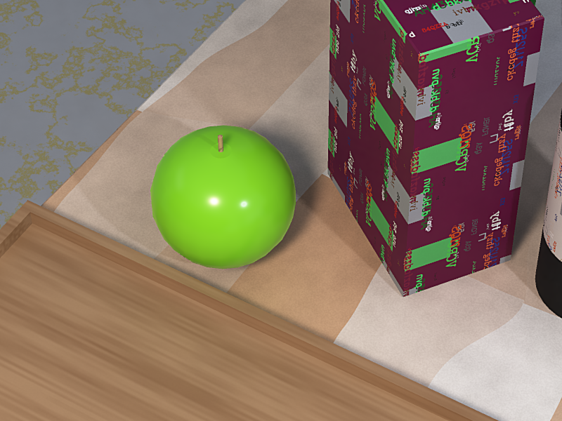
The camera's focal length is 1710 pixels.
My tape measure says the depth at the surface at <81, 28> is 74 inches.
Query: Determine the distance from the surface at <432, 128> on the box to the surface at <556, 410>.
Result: 5.1 inches.
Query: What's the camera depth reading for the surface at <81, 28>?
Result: 74 inches.
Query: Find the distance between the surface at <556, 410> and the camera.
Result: 27.6 inches.
